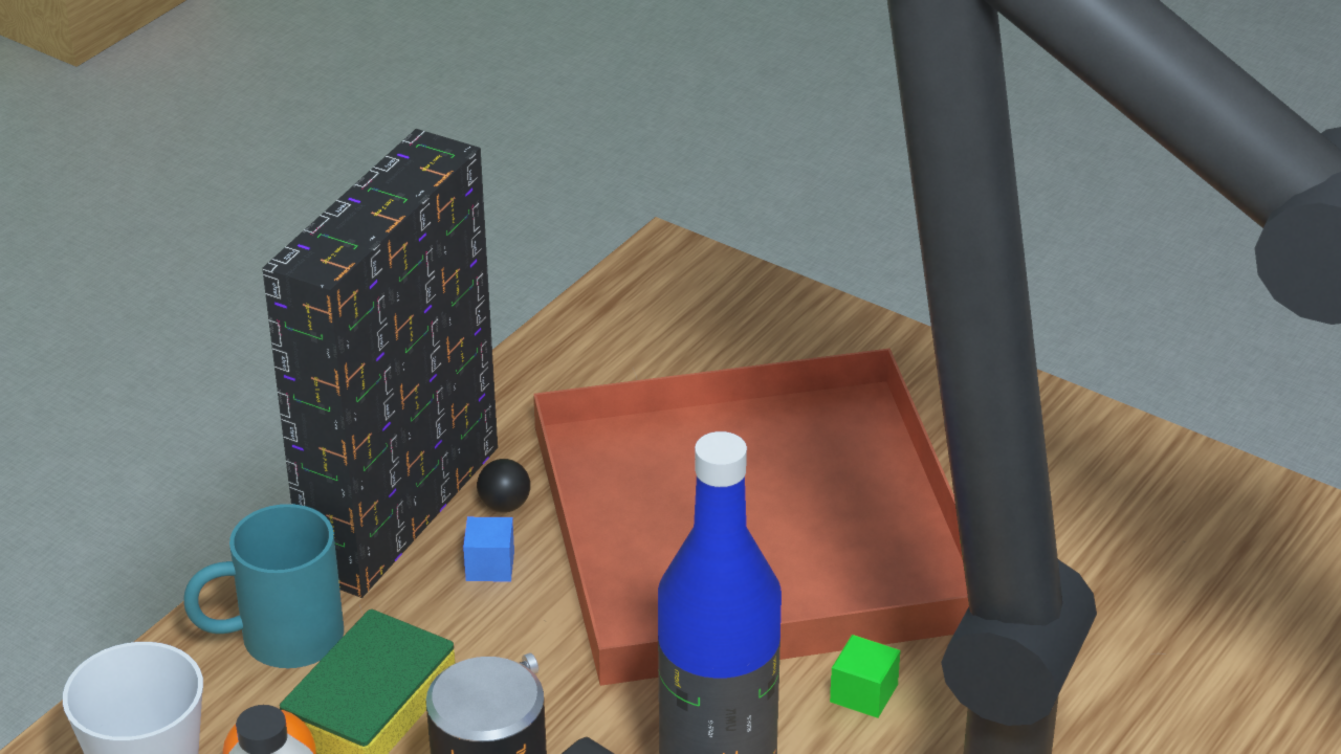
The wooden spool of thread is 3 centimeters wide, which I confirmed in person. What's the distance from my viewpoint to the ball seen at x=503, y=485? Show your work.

Actual size ~ 3.8 cm
Edge pixels: (477, 485), (529, 485)
Size in the image = 529 - 477 = 52 px
Focal length ~ 2660 px
Depth = focal length * actual size / size in the image = 2660 * 3.8 / 52 = 194.4 cm
